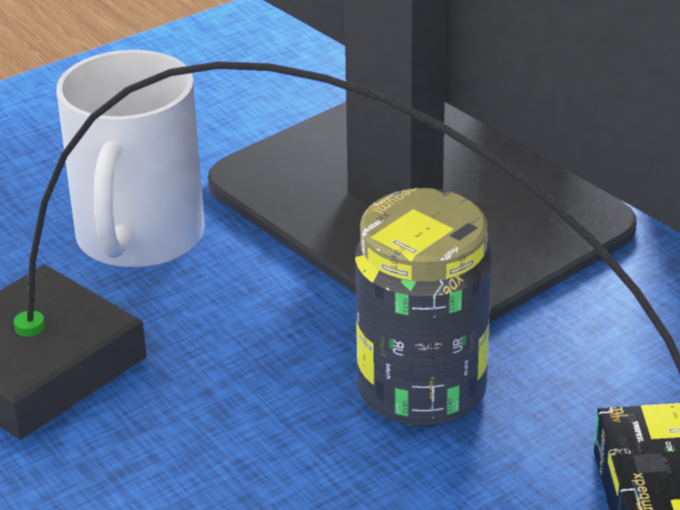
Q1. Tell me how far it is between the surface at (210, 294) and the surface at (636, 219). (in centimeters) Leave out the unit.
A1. 24.9

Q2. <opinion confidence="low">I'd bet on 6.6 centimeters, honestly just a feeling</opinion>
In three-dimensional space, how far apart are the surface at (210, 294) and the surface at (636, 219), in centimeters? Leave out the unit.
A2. 24.9

